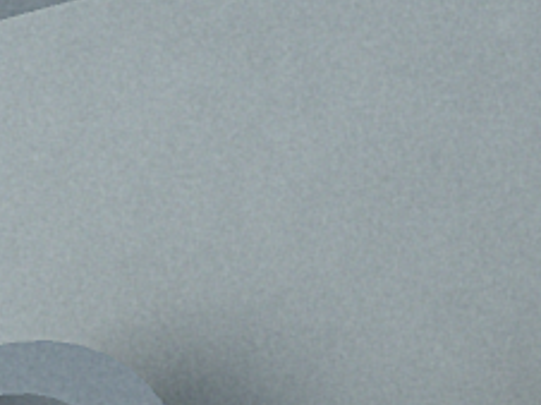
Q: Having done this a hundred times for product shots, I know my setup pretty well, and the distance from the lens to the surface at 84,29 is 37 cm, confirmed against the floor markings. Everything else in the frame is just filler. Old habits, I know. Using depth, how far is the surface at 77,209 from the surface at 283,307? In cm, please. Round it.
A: Around 10 cm
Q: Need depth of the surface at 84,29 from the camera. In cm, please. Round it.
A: 37 cm
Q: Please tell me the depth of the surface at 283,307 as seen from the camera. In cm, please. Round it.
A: Around 26 cm
